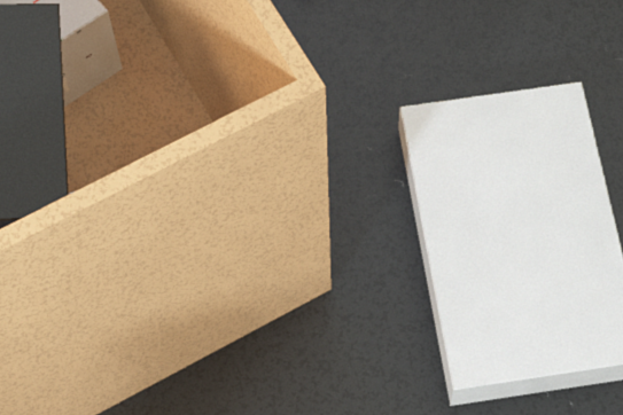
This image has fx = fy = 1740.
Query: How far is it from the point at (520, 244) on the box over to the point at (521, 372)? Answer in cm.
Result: Looks like 6.6 cm.
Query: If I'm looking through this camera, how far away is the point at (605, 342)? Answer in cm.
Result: I'd estimate 84.1 cm.
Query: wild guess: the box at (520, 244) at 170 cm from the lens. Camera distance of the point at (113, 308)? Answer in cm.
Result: Estimated at 75.9 cm.
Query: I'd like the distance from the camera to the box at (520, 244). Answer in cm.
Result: The camera is 86.2 cm from the box at (520, 244).
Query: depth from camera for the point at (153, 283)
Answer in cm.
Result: Looks like 75.9 cm.
